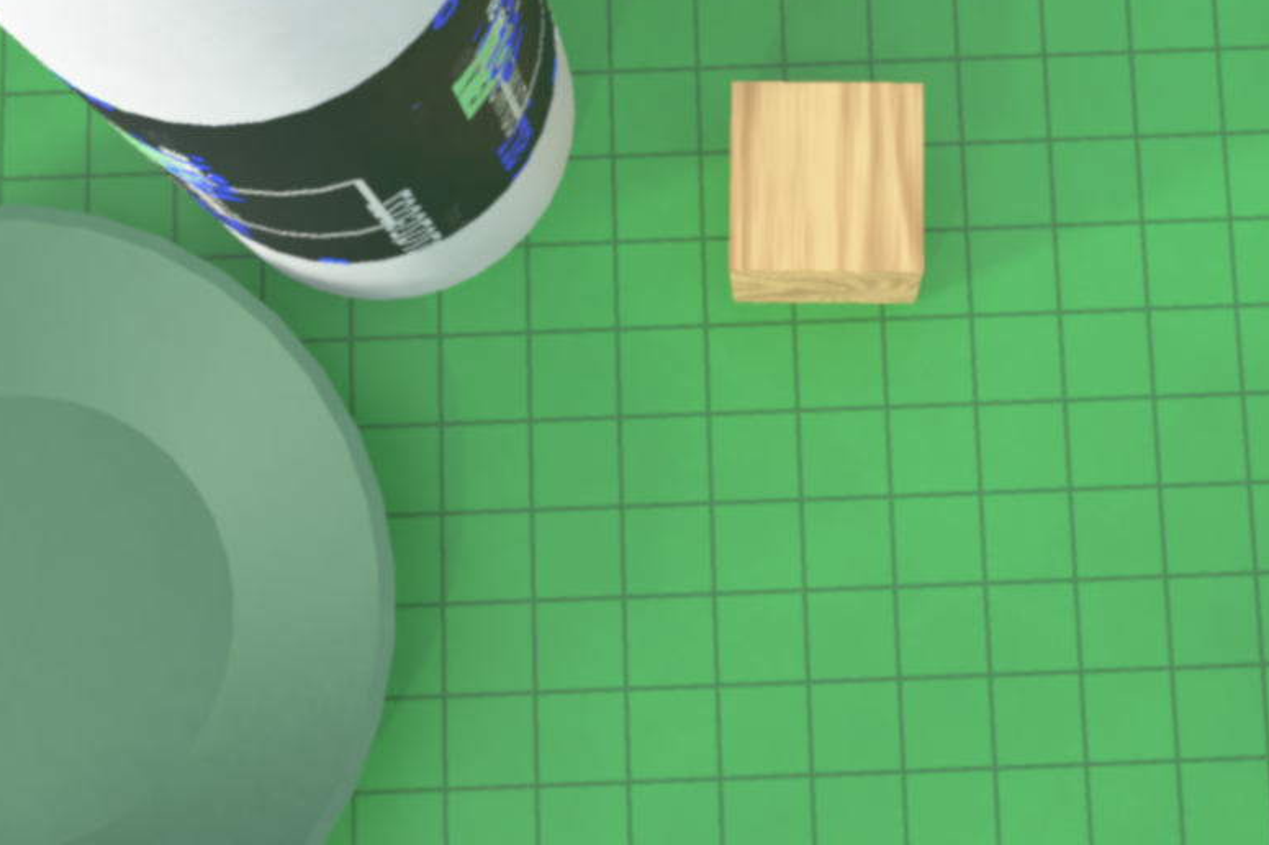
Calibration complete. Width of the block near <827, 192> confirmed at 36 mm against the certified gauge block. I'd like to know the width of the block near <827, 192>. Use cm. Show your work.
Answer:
Physical span ≈ 3.6 cm (from the question)
Answer: 3.6 cm
